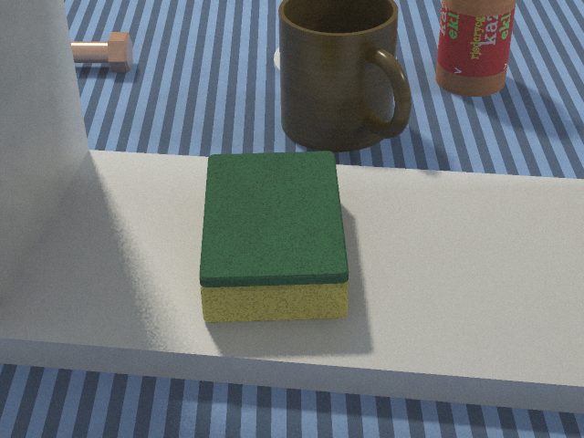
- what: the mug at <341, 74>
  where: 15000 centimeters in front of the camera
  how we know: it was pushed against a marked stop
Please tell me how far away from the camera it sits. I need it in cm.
Roughly 56.5 centimeters. The 15000 centimeters figure must have the wrong number or unit.
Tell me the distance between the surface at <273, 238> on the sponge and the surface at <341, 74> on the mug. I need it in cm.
Around 15.1 centimeters.
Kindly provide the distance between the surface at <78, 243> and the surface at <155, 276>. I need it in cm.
Close to 5.2 centimeters.
